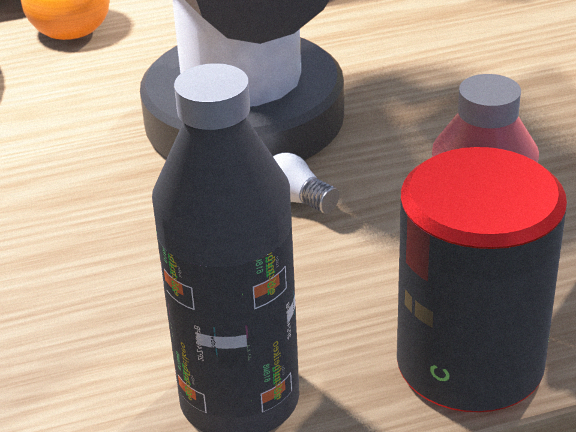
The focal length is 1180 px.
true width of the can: 3 inches
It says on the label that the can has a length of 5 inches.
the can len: 5 inches
